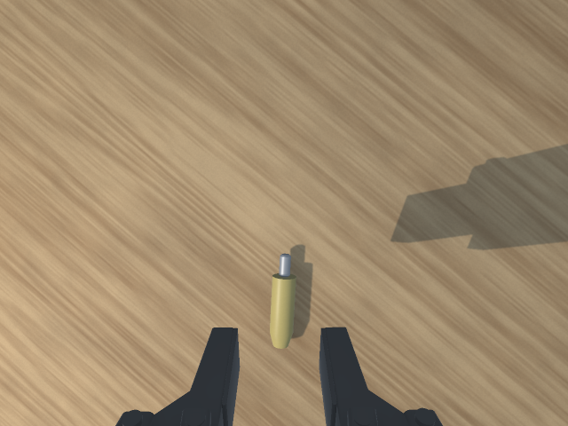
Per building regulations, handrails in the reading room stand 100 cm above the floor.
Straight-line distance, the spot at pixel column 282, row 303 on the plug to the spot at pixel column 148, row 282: 7 cm.
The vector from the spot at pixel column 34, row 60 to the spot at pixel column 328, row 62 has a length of 15 cm.
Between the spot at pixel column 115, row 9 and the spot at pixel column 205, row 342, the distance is 18 cm.
